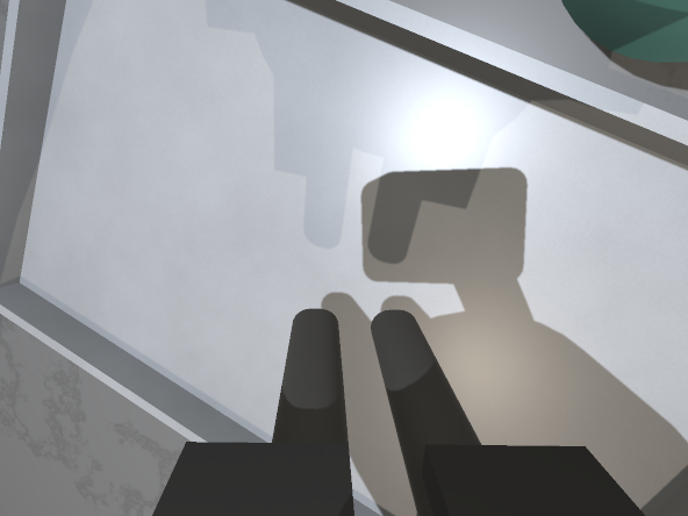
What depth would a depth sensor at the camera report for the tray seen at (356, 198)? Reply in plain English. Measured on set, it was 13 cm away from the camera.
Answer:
13 cm.
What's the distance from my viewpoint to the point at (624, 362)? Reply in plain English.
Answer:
It's 12.2 cm away.
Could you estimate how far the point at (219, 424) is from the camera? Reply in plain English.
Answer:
15.9 cm.
